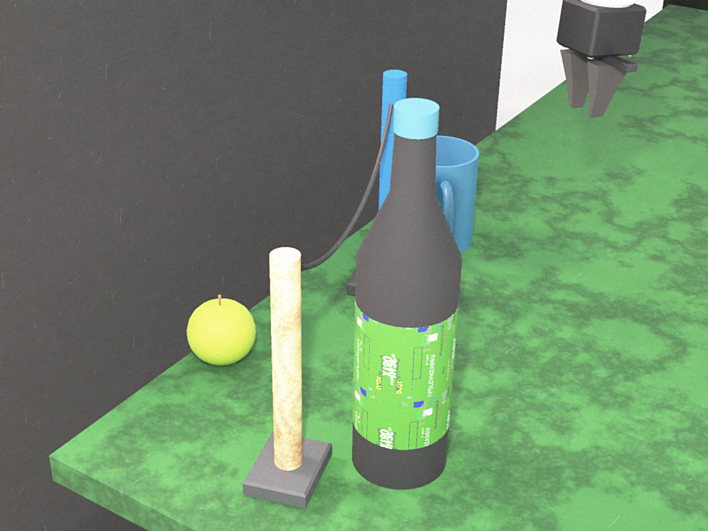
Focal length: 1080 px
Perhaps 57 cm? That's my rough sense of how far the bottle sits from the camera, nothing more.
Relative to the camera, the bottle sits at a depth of 75 cm.
